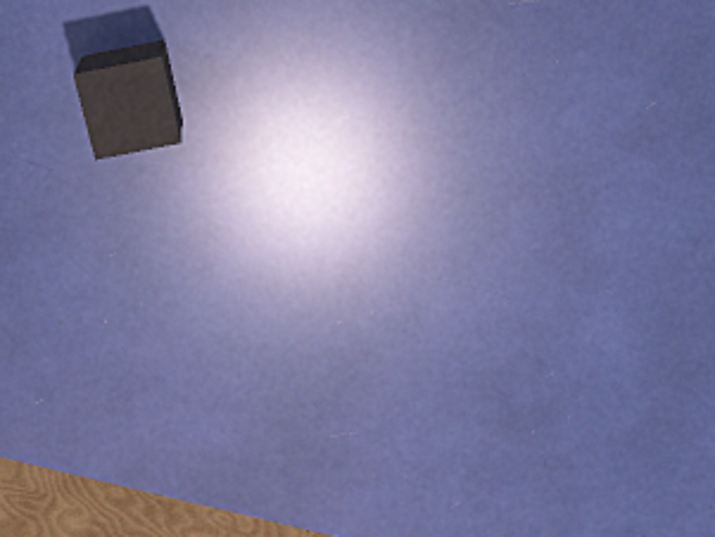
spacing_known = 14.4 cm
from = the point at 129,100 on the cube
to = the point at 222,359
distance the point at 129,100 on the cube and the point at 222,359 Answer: 14.4 cm
